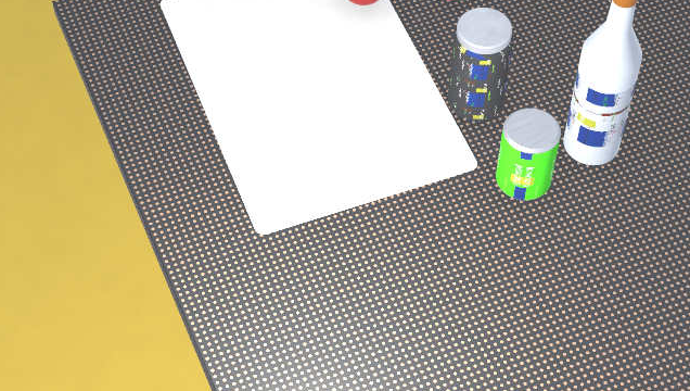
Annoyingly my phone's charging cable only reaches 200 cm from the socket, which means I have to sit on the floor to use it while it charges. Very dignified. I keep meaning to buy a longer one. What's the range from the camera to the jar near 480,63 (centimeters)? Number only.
196
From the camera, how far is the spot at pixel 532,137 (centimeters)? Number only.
191
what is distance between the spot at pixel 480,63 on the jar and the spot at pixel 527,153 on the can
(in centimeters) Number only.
14
